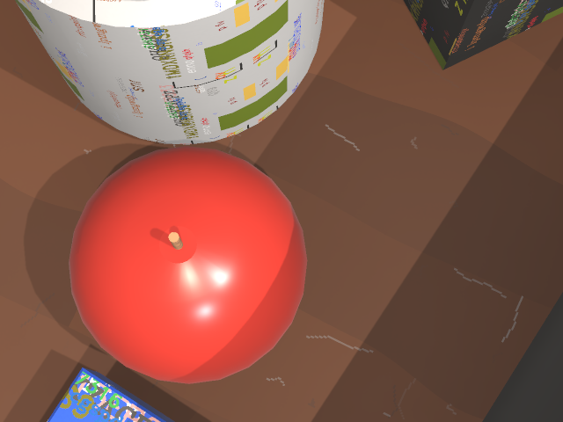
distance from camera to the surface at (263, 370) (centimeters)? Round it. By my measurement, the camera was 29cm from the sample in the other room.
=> 31cm
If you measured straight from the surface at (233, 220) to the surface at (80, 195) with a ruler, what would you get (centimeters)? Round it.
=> 8cm
